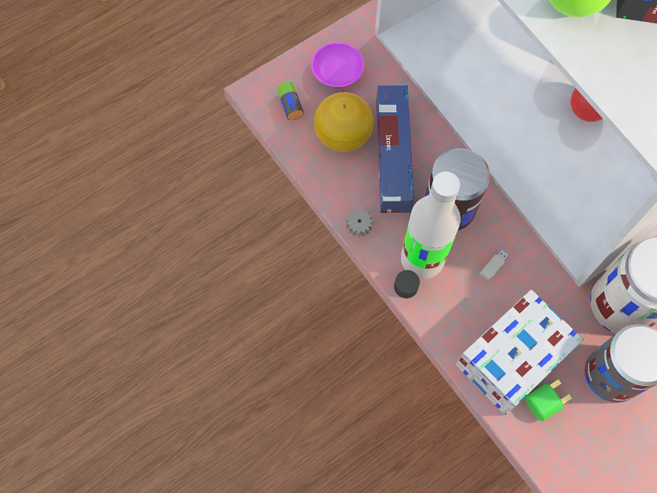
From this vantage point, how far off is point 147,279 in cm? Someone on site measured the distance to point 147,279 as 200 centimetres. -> 200
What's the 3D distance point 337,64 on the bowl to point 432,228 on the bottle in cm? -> 38.6
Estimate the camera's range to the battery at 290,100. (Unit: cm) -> 119.1
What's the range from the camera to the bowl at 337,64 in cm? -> 124
